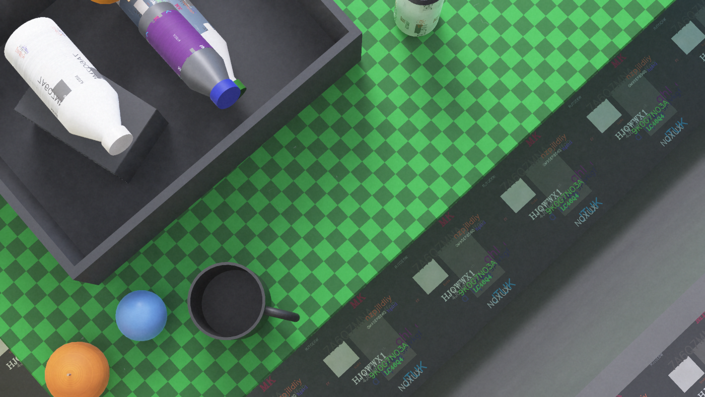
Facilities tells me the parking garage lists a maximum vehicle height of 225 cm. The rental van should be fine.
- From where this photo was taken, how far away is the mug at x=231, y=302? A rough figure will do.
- 127 cm.
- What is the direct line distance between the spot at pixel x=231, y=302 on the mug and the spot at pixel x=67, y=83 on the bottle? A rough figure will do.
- 31 cm.
